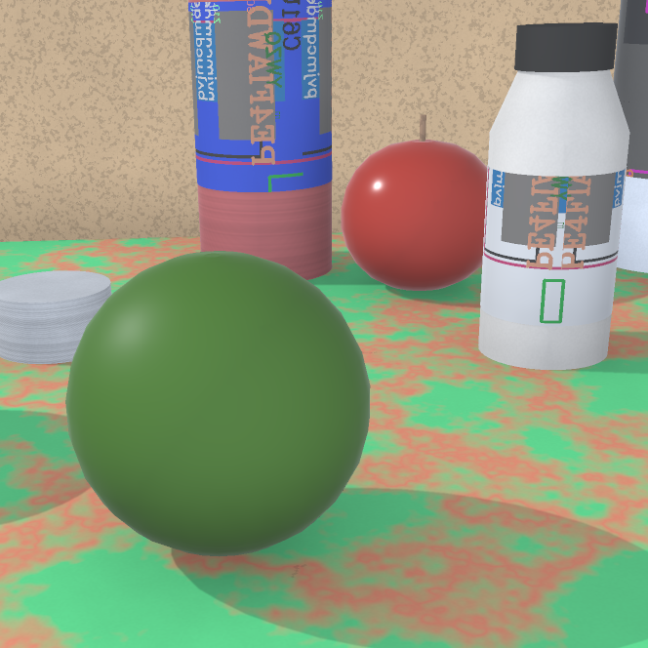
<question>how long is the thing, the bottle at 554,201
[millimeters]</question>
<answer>106 millimeters.</answer>
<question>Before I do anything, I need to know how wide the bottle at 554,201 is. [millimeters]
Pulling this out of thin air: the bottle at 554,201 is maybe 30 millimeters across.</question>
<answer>42 millimeters.</answer>
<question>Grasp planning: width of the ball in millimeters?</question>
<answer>63 millimeters.</answer>
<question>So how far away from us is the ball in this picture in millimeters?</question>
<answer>195 millimeters.</answer>
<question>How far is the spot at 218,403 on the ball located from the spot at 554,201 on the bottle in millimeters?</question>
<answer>170 millimeters.</answer>
